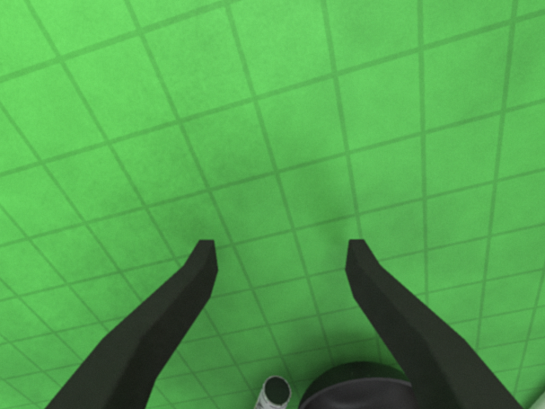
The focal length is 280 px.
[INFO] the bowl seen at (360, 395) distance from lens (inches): 8.5
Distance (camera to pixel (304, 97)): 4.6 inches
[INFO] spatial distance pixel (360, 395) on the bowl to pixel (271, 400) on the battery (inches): 3
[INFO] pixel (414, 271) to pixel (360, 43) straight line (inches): 4.9
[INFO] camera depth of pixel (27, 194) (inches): 5.4
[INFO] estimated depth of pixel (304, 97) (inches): 4.6
